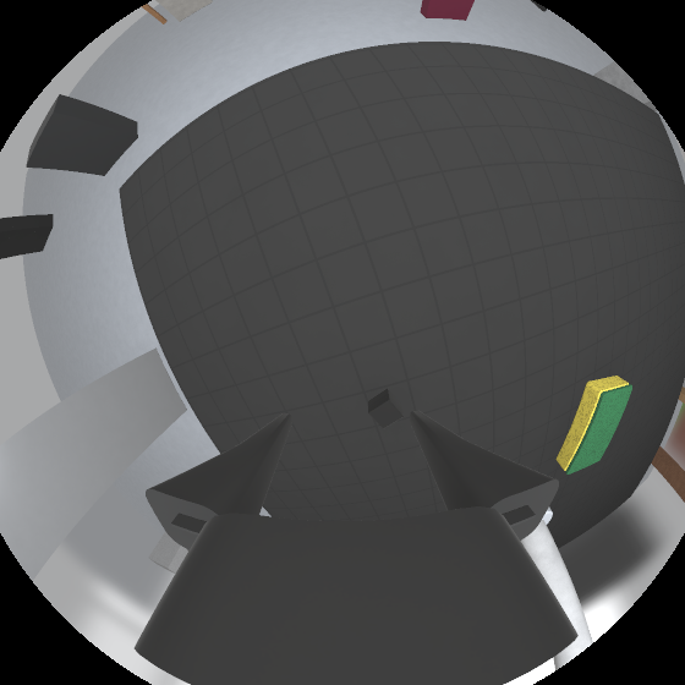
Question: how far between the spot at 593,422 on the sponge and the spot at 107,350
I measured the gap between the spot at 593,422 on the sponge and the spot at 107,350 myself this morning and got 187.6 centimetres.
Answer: 187.6 centimetres.

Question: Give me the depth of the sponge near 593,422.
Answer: 11.8 centimetres.

